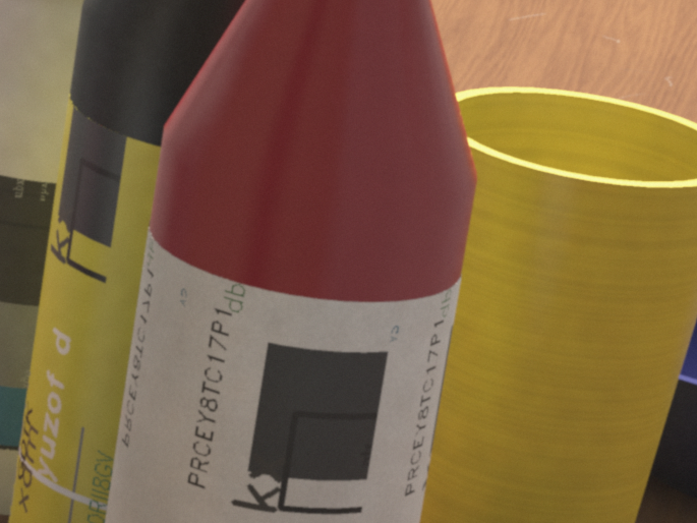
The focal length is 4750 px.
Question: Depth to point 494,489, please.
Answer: 102.2 cm

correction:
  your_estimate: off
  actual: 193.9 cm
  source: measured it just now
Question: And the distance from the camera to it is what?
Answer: 193.9 cm

